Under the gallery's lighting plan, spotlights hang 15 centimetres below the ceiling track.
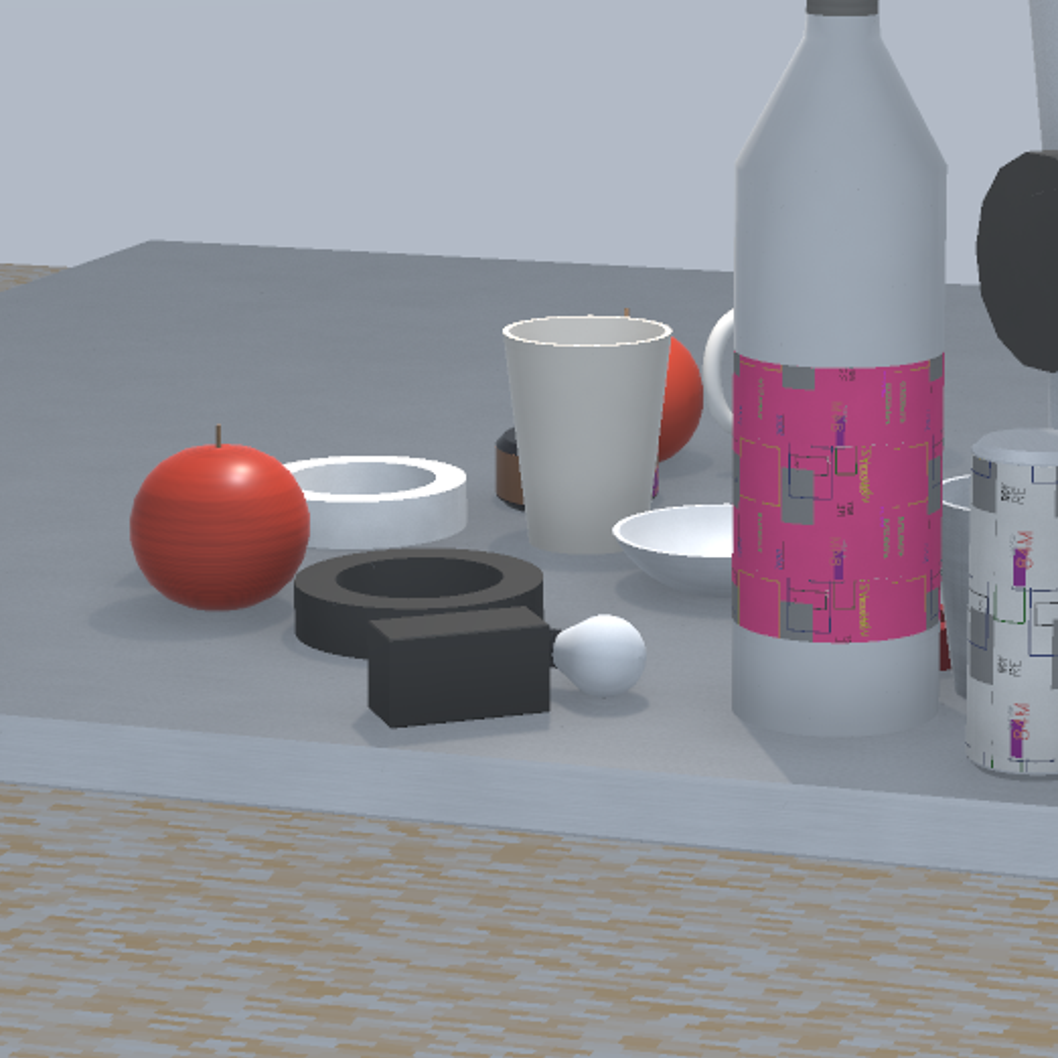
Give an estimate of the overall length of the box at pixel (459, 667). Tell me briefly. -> close to 8 centimetres
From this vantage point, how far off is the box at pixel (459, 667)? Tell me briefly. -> That's 157 centimetres.
